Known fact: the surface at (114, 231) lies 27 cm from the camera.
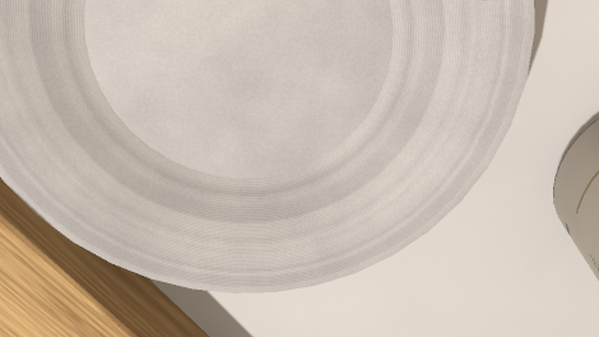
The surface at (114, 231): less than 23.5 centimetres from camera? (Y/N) N
